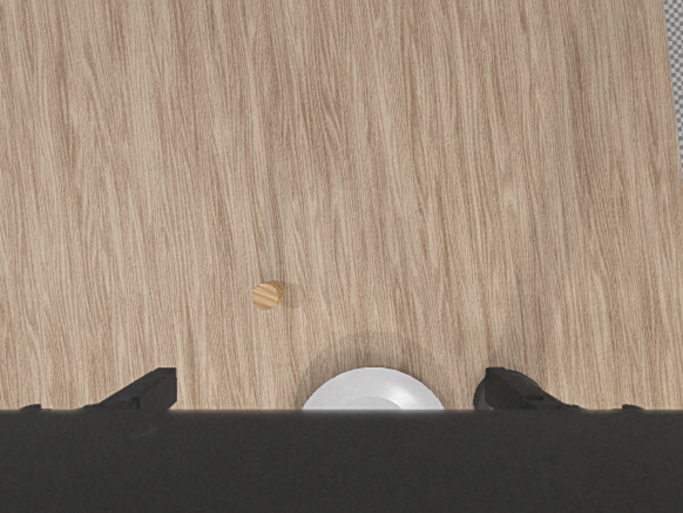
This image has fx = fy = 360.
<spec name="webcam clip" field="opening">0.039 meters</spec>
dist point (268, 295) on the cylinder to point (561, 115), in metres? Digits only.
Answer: 0.455
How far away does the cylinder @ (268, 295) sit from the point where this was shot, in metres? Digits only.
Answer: 0.414
